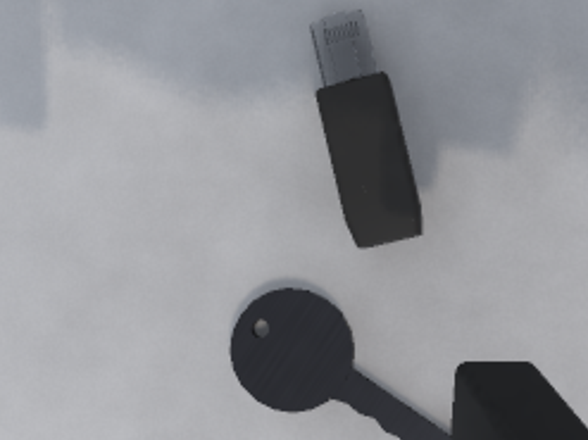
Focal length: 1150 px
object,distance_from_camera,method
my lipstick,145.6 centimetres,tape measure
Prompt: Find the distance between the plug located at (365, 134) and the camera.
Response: ~24.7 centimetres

